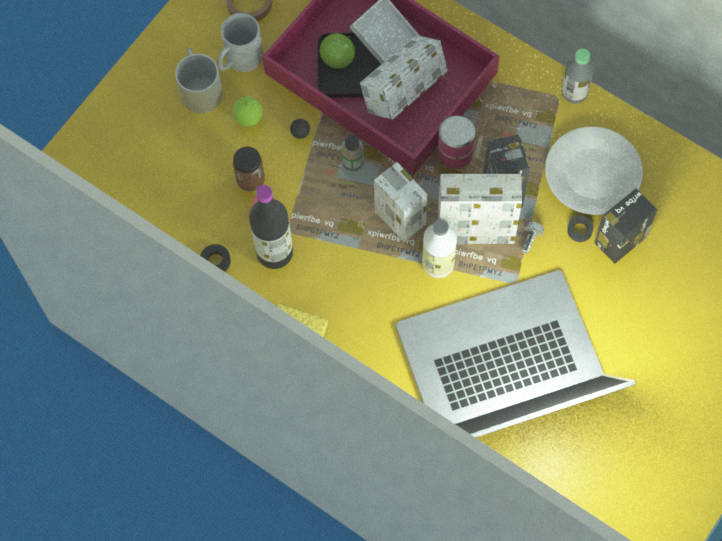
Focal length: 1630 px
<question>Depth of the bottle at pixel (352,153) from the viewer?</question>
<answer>about 11 feet</answer>
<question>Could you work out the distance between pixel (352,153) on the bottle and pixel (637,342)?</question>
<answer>about 2.3 feet</answer>
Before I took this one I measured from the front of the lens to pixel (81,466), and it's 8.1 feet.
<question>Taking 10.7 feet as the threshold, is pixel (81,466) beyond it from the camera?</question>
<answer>nope</answer>
